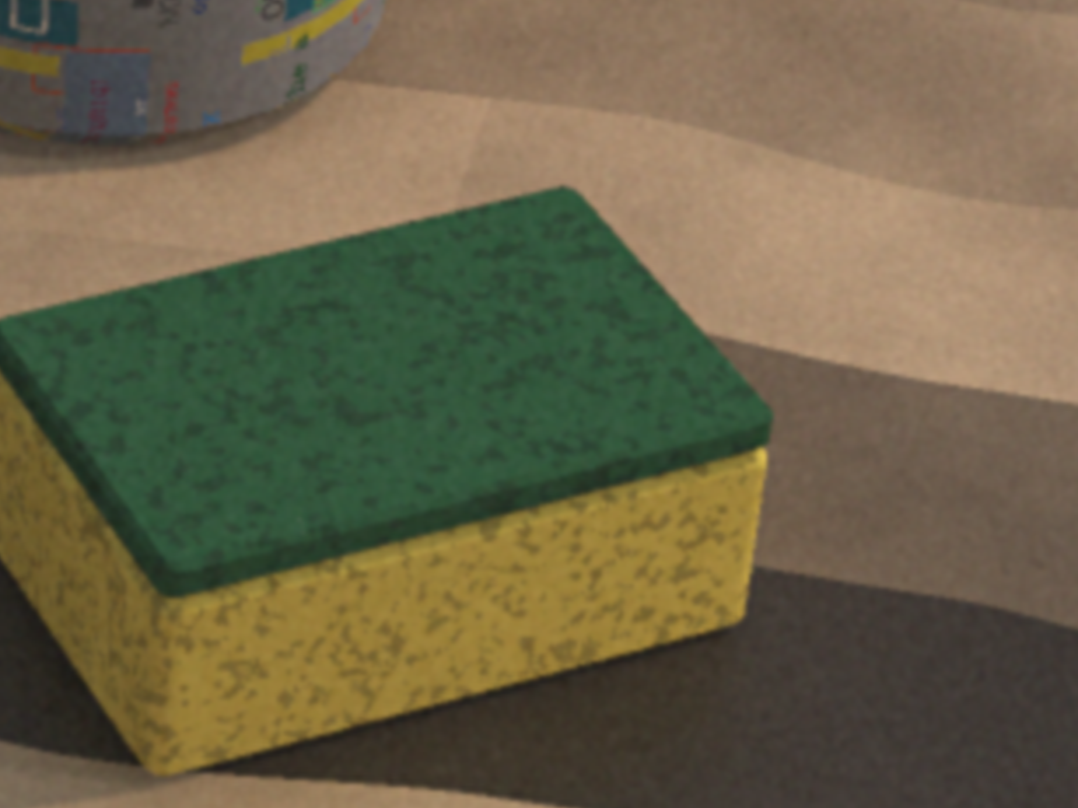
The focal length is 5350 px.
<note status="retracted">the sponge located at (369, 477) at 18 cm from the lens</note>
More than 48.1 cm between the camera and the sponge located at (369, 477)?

yes

